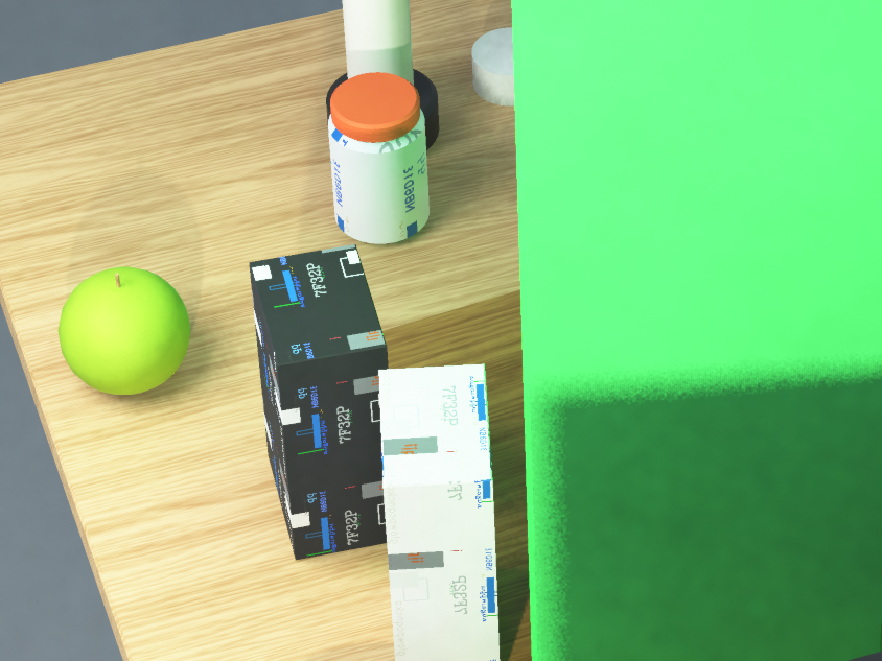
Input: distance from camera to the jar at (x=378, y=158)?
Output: around 7.5 ft
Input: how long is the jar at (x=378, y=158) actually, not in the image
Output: around 0.4 ft
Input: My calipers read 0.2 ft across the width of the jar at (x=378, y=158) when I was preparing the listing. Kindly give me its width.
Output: 0.2 ft
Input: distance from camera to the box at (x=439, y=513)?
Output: around 6.4 ft
